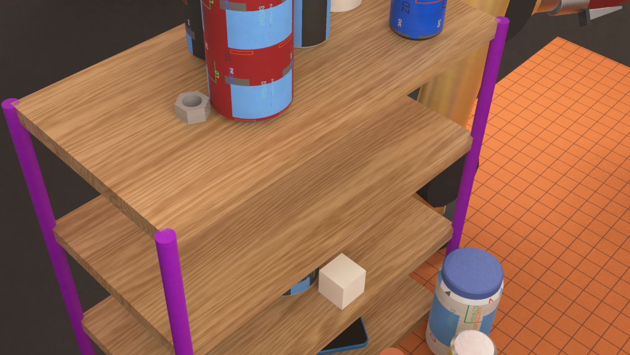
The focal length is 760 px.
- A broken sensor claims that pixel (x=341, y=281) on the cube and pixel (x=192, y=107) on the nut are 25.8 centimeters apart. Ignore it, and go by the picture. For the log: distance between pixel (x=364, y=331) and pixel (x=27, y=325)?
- 112.2 centimeters
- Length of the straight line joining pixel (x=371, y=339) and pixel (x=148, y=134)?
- 51.2 centimeters
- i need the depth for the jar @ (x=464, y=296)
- 91.5 centimeters
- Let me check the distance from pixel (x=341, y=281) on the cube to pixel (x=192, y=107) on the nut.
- 30.9 centimeters
